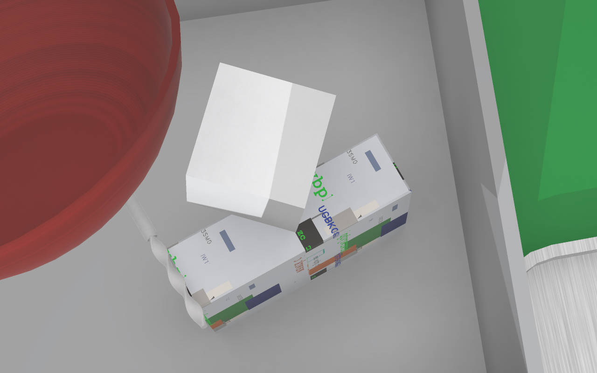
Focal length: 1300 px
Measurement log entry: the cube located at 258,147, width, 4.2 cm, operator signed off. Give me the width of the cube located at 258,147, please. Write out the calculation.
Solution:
True size = 4.2 cm (given)
Answer: 4.2 cm
